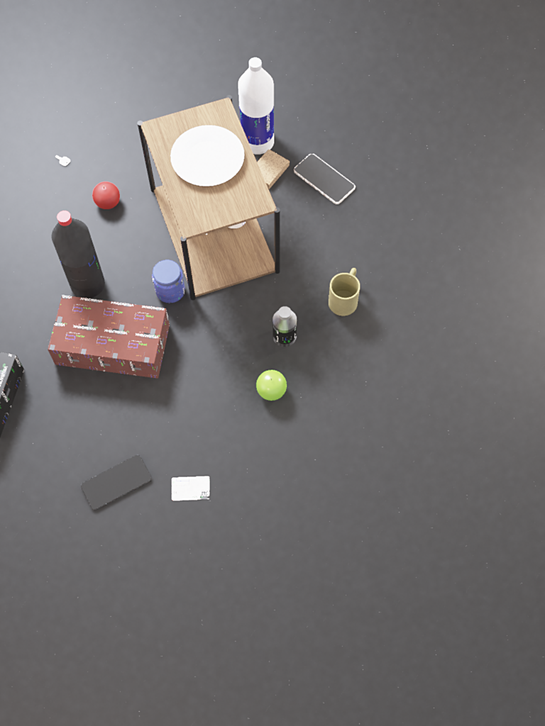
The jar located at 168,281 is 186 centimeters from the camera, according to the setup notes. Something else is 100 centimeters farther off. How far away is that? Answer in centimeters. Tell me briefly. That comes to 286 centimeters.
